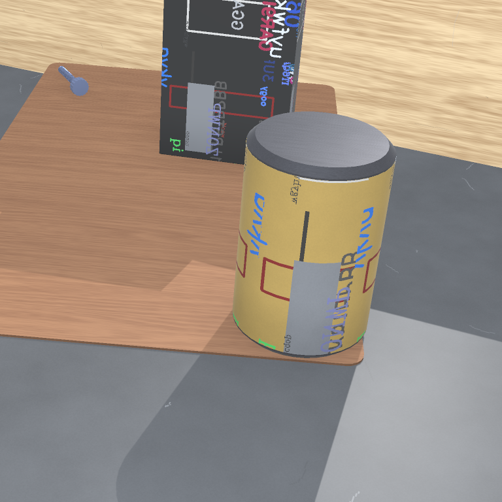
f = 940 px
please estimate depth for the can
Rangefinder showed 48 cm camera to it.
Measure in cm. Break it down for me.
Depth ≈ 48.0 cm (from the question)
No estimate is needed, so the answer is 48.0 cm.
